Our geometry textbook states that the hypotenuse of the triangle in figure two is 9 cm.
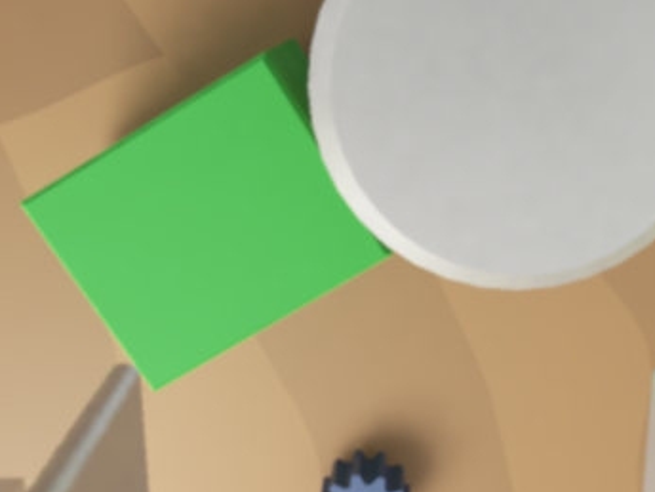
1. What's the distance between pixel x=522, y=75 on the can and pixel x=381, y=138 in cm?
2.6
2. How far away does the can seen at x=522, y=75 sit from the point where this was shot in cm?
14.1
